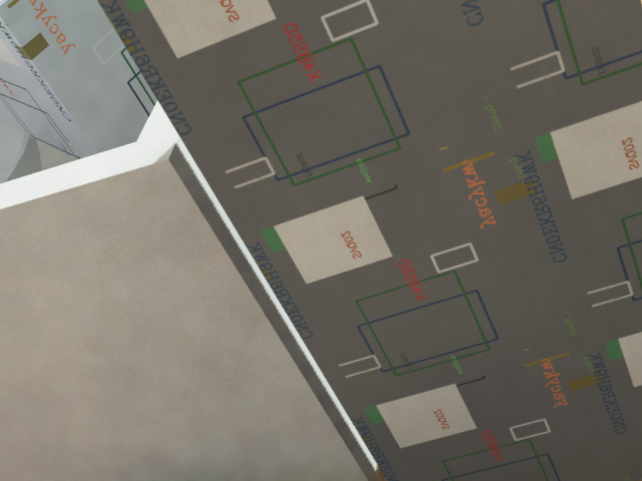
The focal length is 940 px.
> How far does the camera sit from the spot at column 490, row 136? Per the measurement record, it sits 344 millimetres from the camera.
344 millimetres.
